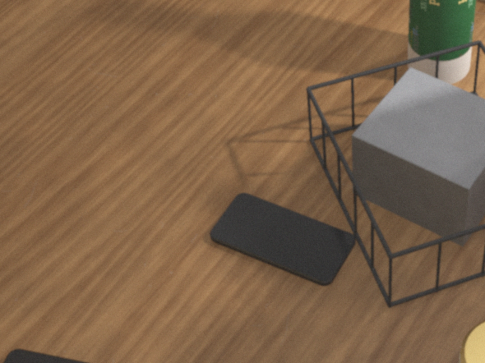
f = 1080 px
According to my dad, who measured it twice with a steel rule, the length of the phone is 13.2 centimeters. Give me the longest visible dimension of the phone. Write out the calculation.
Actual size ~ 13.2 cm (your figure)
So the length is 13.2 cm.
